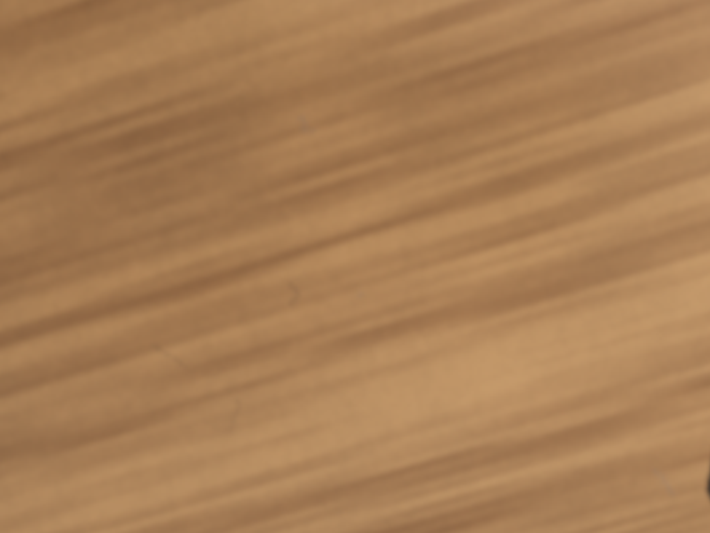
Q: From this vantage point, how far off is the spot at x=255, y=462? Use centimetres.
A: The spot at x=255, y=462 sits 17.8 centimetres from the camera.
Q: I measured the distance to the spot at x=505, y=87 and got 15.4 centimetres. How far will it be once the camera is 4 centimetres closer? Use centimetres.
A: It works out to 11.4 centimetres.
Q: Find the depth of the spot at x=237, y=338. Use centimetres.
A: The z-distance from the camera to the spot at x=237, y=338 is 16.8 centimetres.
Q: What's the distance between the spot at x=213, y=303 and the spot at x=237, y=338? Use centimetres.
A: From the spot at x=213, y=303 to the spot at x=237, y=338 it is 0.6 centimetres.
